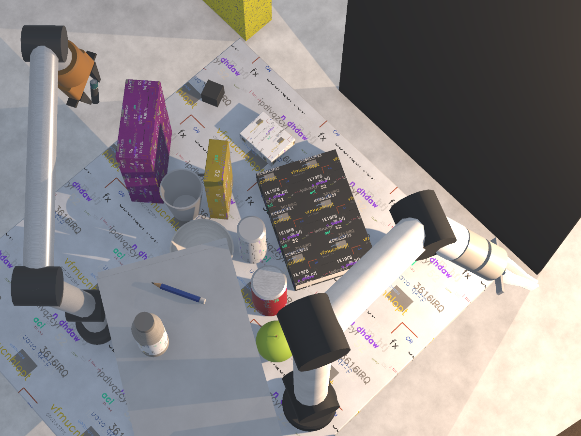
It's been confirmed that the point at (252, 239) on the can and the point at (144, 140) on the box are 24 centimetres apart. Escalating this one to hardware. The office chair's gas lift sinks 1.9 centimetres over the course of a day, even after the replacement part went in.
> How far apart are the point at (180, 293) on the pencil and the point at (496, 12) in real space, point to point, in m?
In the real scene, the point at (180, 293) on the pencil and the point at (496, 12) are separated by 0.77 meters, point to point.
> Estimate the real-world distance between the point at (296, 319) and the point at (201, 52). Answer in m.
The point at (296, 319) and the point at (201, 52) are 1.61 meters apart.
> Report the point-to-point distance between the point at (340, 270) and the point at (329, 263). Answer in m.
Taking depth into account, the point at (340, 270) and the point at (329, 263) are 0.02 meters apart.
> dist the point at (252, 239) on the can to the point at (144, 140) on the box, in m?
Measured point to point, the point at (252, 239) on the can and the point at (144, 140) on the box are 0.24 meters apart.
